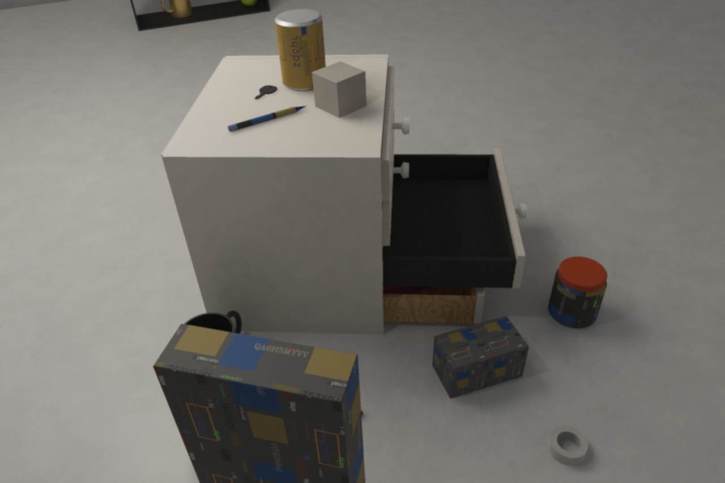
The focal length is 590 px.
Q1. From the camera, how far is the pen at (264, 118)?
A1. Around 34.3 inches

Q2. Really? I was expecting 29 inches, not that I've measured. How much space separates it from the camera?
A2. Around 34.3 inches

